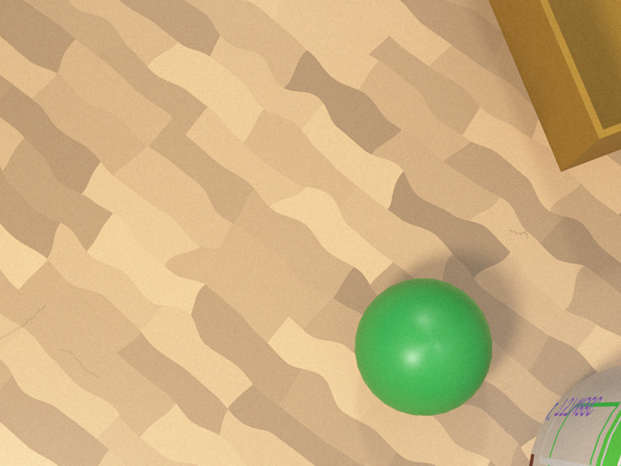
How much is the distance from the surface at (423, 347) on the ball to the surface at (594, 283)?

7.4 centimeters.

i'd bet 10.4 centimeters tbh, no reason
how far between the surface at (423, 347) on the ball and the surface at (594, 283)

7.4 centimeters.

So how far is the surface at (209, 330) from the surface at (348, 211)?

5.7 centimeters.

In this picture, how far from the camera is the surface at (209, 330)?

34.6 centimeters.

